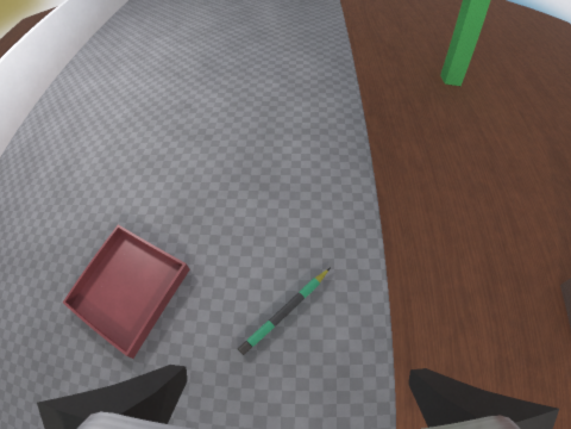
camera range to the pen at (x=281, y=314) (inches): 14
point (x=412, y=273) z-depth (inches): 51.2
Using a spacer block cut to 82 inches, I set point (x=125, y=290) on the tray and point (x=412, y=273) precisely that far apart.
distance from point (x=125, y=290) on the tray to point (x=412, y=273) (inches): 82
